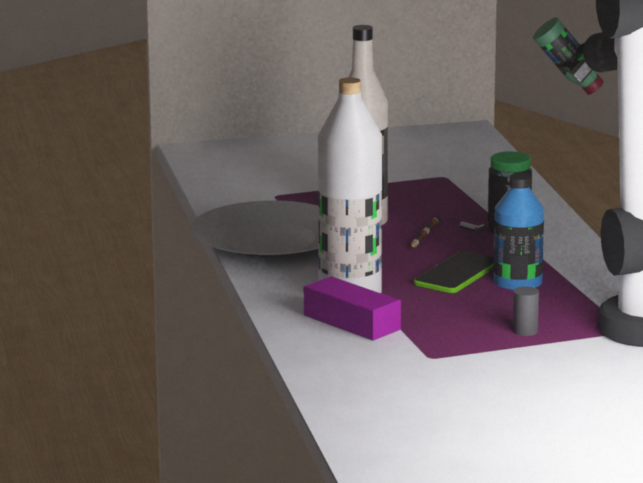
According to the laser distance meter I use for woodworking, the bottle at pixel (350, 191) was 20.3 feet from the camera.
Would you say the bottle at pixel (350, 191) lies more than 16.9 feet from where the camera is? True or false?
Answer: true
